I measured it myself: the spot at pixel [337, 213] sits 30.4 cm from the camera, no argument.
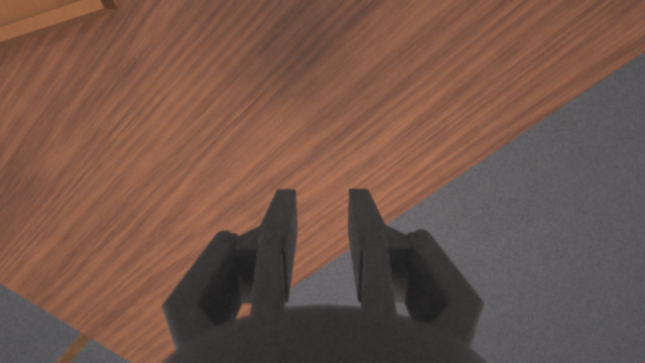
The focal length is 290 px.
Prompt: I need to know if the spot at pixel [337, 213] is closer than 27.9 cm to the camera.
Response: no

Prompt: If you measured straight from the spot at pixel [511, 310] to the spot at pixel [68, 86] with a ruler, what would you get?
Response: about 210.1 cm

